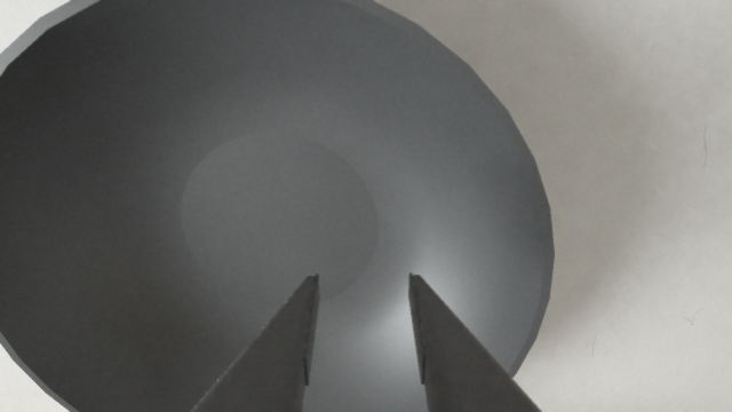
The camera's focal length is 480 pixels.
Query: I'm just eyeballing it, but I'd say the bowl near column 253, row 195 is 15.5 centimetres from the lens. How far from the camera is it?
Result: 19 centimetres
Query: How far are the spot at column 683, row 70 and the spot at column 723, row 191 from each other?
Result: 5.5 centimetres
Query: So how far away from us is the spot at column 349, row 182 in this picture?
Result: 18.6 centimetres
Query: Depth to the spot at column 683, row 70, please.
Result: 17 centimetres
